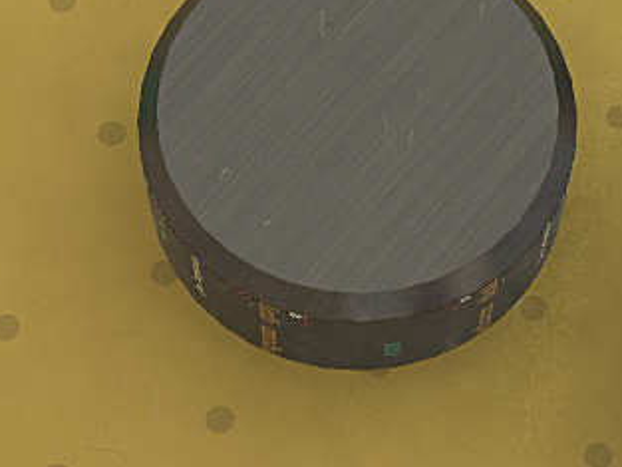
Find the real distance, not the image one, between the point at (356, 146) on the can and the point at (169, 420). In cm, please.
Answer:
6.6
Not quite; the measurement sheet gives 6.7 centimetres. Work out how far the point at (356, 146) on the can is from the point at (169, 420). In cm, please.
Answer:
6.7
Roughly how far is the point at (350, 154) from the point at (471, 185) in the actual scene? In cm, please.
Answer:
2.4
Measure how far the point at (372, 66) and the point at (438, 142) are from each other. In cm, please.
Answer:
2.1
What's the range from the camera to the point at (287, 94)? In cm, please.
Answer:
43.3
